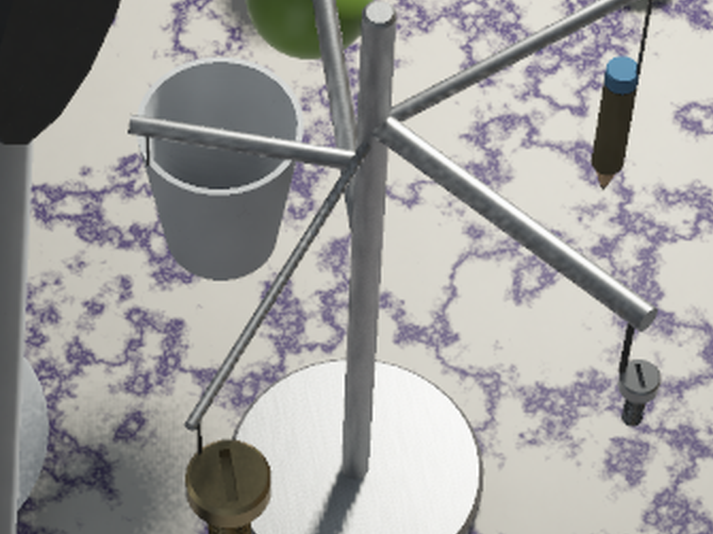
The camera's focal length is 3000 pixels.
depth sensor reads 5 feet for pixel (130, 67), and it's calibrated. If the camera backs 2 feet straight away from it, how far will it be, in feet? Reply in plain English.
It works out to 7 feet.
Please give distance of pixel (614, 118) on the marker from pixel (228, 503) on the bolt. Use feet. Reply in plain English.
Taking depth into account, pixel (614, 118) on the marker and pixel (228, 503) on the bolt are 0.9 feet apart.
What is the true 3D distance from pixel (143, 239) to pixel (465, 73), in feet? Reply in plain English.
From pixel (143, 239) to pixel (465, 73) it is 1.1 feet.
